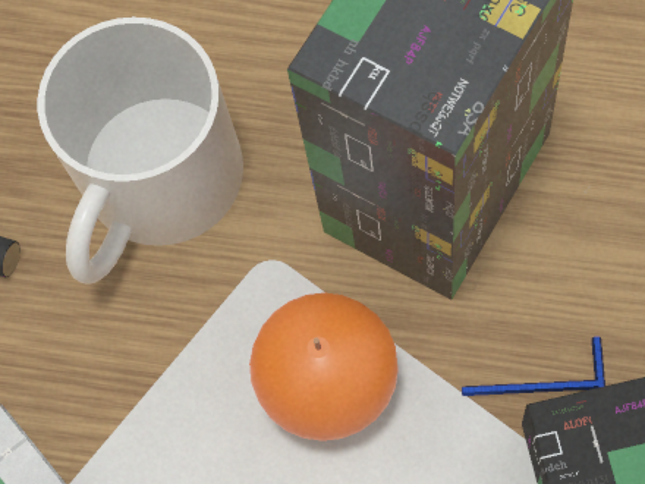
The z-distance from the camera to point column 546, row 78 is 58 centimeters.
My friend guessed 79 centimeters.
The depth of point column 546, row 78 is 58 centimeters.
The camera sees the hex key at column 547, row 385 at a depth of 61.6 centimeters.
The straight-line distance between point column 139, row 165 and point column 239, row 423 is 13.9 centimeters.
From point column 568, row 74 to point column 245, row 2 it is 16.8 centimeters.
